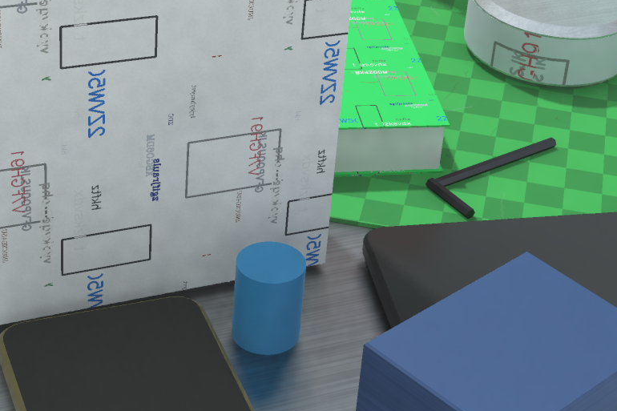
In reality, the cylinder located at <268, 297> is 2.5 cm wide.
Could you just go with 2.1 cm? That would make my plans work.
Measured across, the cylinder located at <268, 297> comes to 2.5 cm.
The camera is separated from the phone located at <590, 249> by 66.5 cm.
